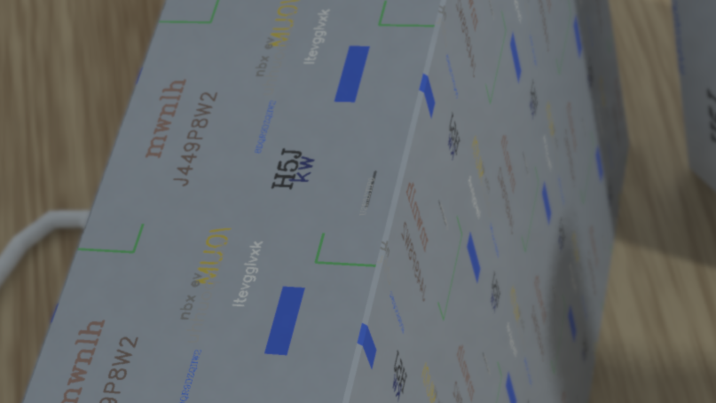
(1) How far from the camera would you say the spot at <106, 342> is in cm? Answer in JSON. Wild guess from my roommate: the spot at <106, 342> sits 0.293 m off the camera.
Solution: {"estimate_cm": 31.7}
